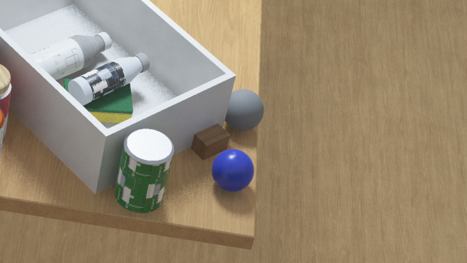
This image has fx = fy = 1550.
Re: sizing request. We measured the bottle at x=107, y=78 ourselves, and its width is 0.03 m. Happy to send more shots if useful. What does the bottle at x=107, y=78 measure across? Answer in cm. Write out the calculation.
Physical span ≈ 3.0 cm (as stated)
There's nothing to calculate: the width is 3.0 cm.
